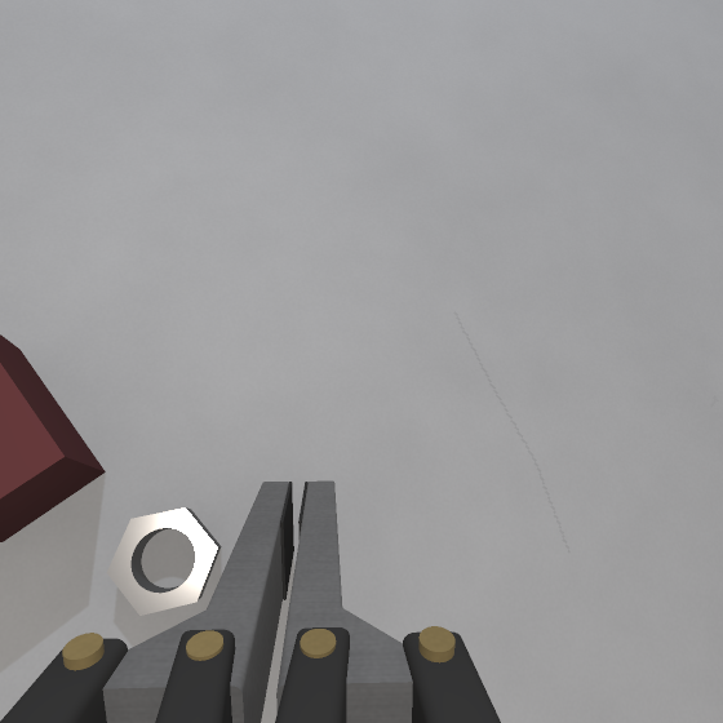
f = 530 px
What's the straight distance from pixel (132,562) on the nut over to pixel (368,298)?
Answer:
approximately 8.6 centimeters
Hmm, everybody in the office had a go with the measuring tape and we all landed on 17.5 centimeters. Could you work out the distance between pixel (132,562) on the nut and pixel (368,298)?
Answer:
17.5 centimeters
